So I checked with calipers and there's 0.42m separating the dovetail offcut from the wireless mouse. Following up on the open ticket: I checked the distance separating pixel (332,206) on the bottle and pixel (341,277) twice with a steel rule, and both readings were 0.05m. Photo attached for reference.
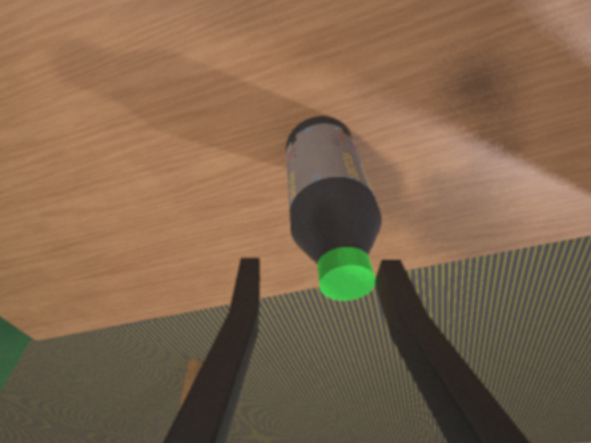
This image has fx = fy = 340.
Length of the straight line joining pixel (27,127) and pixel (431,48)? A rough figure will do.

roughly 0.4m

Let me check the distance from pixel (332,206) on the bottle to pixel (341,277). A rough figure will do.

0.05m

